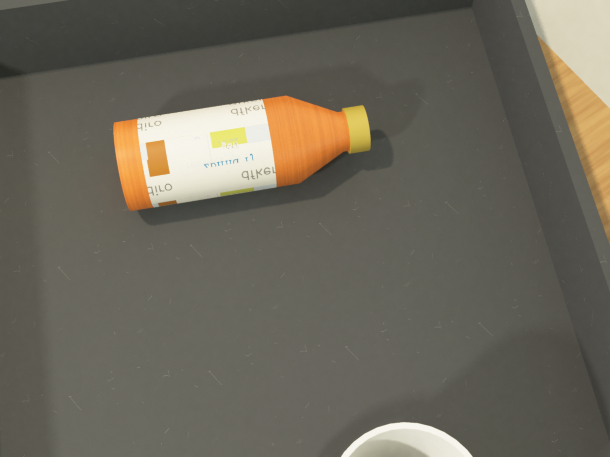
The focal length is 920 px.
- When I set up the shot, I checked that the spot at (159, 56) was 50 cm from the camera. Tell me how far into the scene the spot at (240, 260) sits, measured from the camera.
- Depth: 45.2 cm.
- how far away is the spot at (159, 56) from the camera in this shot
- It's 50 cm.
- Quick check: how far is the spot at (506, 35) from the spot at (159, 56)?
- It comes to 18.5 cm.
